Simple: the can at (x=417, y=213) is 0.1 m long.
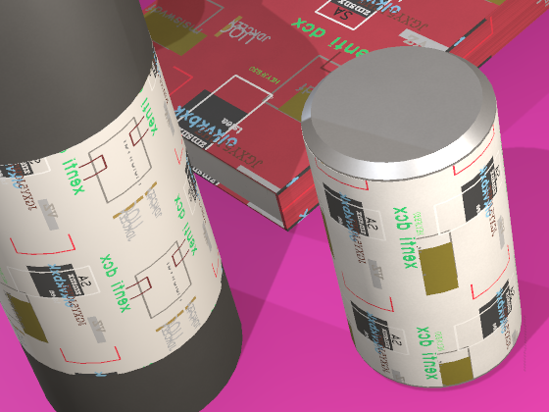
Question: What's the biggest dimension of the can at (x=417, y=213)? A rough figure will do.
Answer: 0.1 m

